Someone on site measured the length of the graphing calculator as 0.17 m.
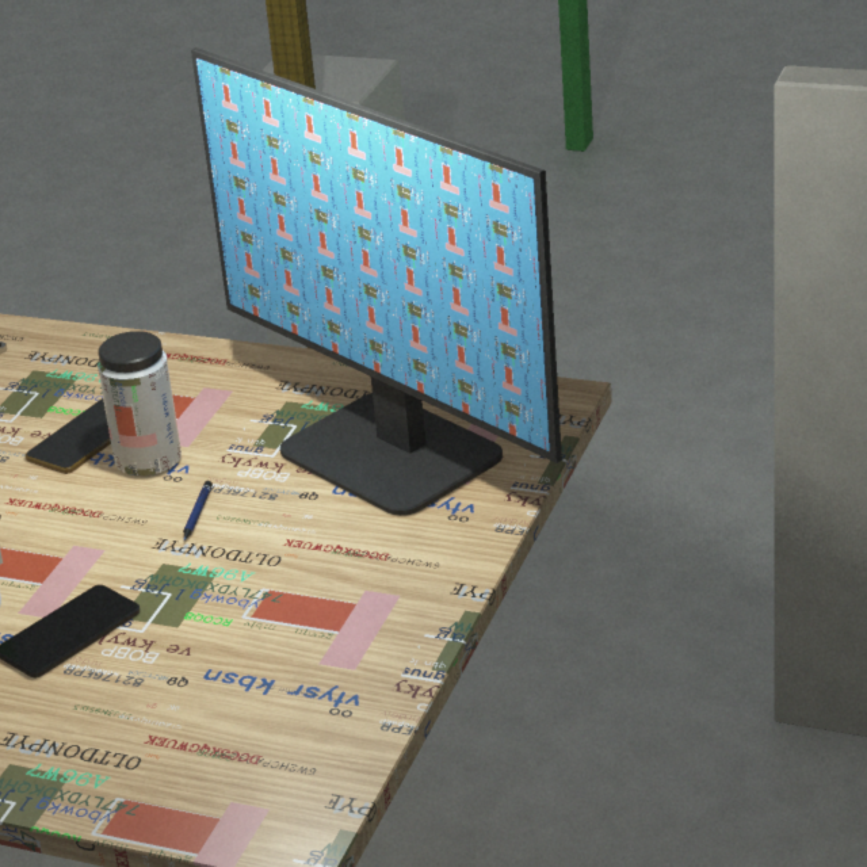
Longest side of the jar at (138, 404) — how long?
0.17 m

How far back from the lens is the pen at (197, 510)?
2.56 m

